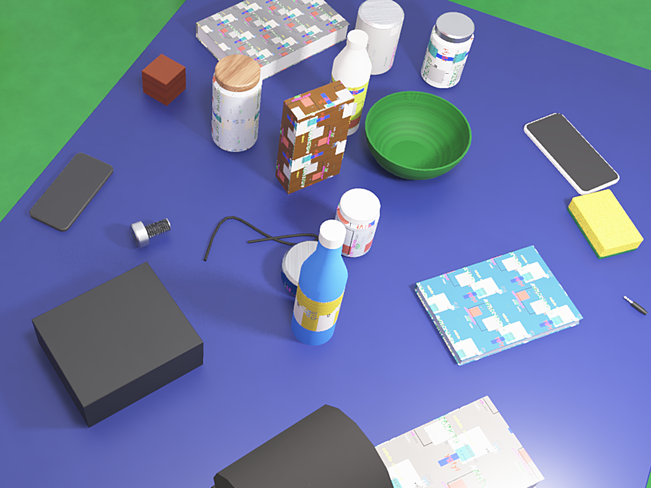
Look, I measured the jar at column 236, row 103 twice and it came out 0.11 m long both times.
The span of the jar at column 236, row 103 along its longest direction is 0.11 m.
